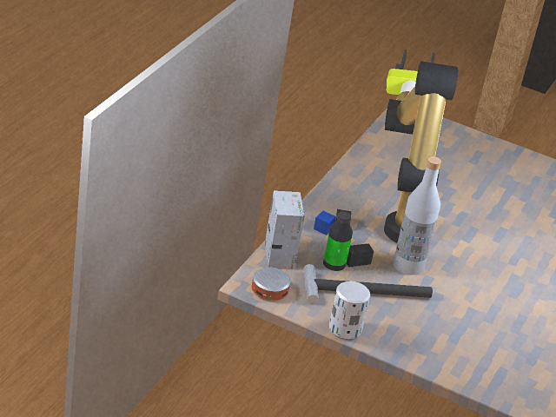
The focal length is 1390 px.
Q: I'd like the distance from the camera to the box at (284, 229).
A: 3.14 m
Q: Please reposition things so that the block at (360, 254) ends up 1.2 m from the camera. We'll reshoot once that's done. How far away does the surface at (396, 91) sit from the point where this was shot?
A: 3.59 m
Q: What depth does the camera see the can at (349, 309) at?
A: 2.98 m
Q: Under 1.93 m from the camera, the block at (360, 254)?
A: no
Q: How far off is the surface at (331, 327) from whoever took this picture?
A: 3.04 m
